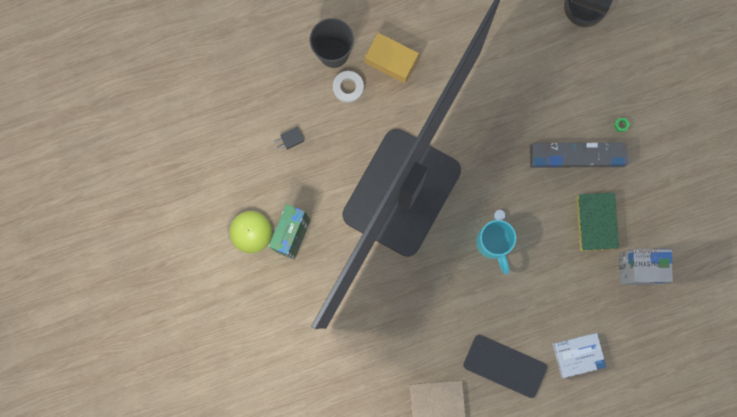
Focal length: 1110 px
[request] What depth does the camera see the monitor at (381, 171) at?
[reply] 2.22 metres.
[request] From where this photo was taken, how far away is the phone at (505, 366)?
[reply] 2.18 metres.
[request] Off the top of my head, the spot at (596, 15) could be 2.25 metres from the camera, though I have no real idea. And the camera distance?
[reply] 2.22 metres.
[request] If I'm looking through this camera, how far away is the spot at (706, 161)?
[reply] 2.22 metres.
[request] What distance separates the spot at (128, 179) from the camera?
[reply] 2.23 metres.
